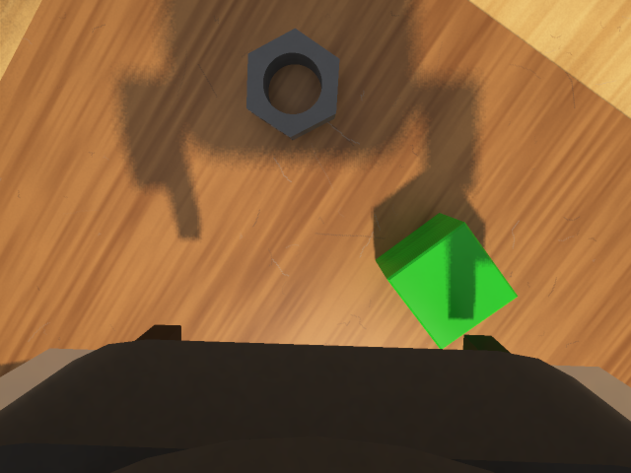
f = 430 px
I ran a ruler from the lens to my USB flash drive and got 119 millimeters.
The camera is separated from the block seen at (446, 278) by 147 millimeters.
